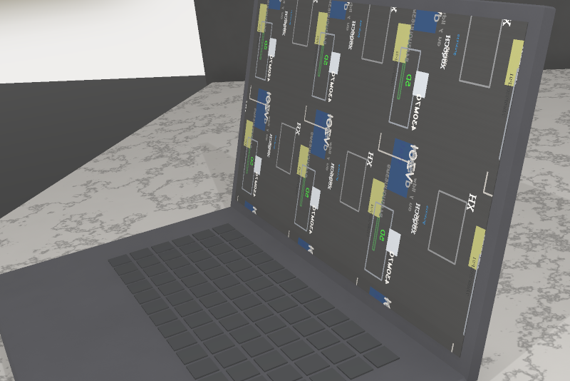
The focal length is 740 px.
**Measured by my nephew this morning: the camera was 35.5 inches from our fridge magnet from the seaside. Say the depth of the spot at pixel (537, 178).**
Approximately 28.3 inches.

